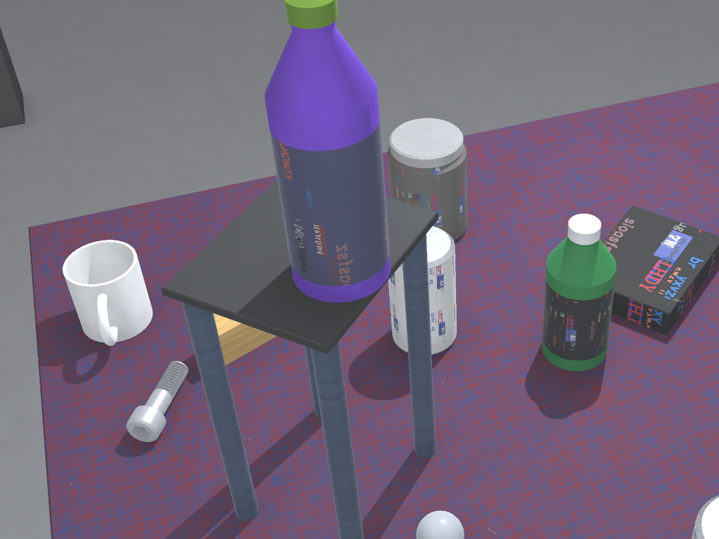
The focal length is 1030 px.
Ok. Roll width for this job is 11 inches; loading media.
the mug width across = 2.7 inches
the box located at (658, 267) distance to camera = 43.1 inches
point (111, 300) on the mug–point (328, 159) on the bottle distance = 19.3 inches
